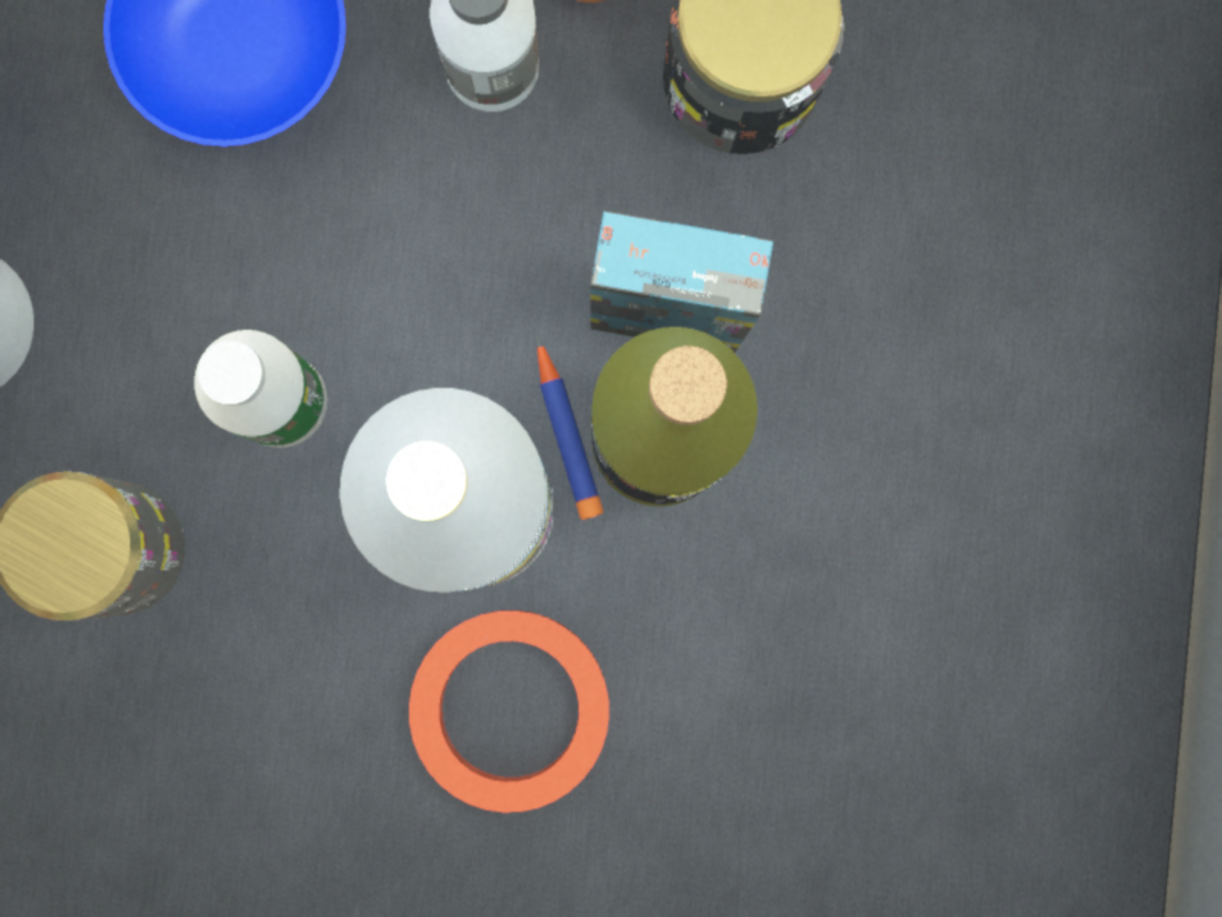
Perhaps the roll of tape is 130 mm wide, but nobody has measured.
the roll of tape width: 107 mm
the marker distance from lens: 1013 mm
